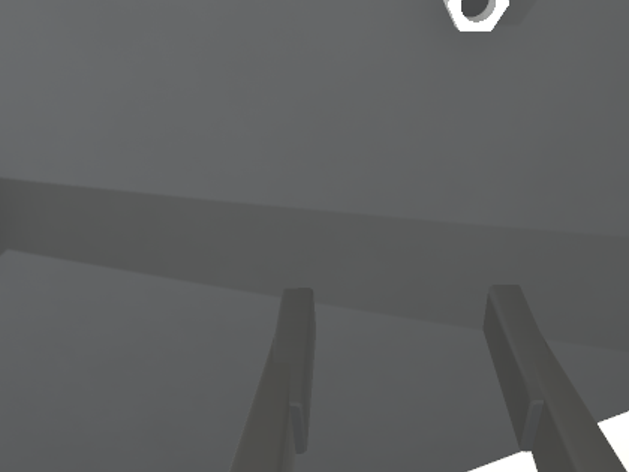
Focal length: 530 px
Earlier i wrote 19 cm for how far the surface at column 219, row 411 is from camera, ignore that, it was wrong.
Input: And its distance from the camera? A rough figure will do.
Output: Around 43 cm.
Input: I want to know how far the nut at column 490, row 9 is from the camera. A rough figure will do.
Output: Around 25 cm.
